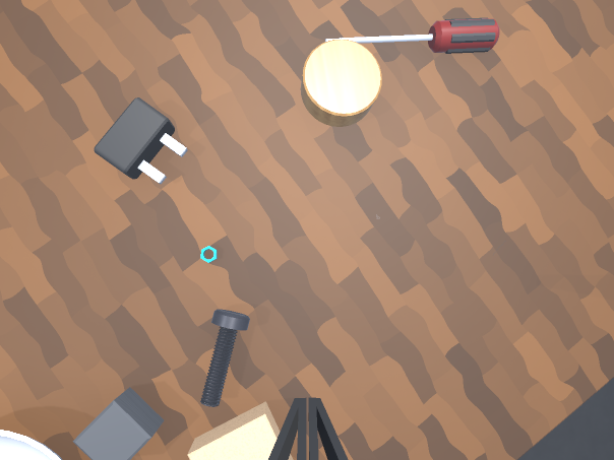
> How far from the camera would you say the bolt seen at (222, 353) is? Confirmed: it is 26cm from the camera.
26cm
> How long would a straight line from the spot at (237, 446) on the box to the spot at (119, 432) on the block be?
Approximately 6.7cm
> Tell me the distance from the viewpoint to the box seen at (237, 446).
Approximately 24.6cm
